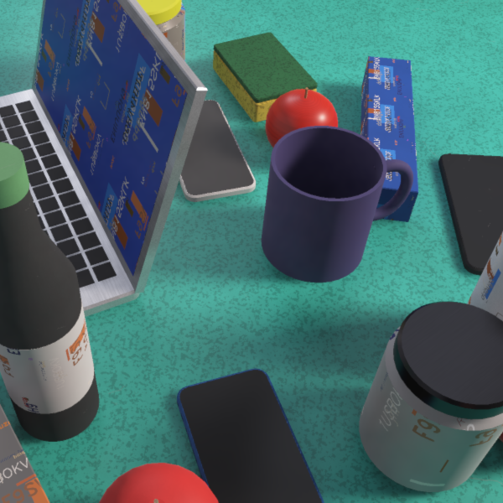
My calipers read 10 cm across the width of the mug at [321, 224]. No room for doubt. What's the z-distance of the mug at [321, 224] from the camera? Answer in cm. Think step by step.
Real span = 10.0 cm, as given
Endpoints: (269, 171), (368, 232)
Span in the image = √((368 − 269)² + (232 − 171)²) = 116 px
Focal length ≈ 690 px
Depth = focal length × real span ÷ span in the image = 690 × 10.0 ÷ 116 = 59.5 cm
